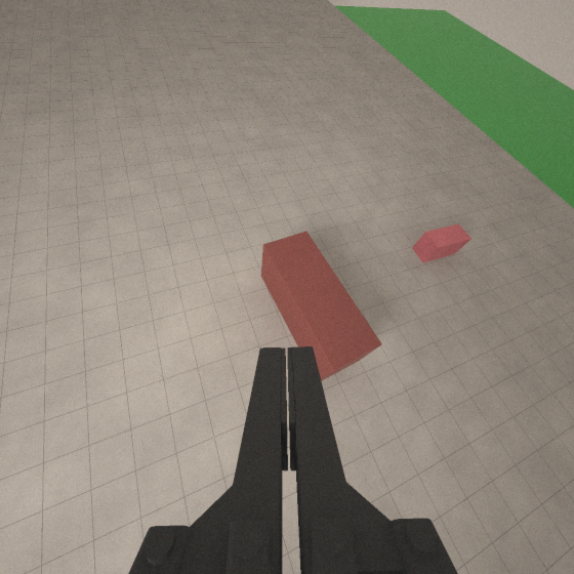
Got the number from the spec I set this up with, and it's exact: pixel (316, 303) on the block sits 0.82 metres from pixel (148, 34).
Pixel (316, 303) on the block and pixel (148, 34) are 0.82 metres apart.
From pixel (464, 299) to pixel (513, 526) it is 0.24 metres.
